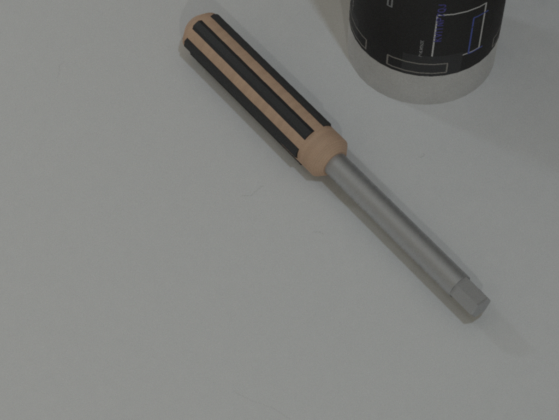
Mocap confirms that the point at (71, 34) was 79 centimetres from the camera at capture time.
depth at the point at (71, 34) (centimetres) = 79
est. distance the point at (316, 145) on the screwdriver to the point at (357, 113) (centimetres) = 5
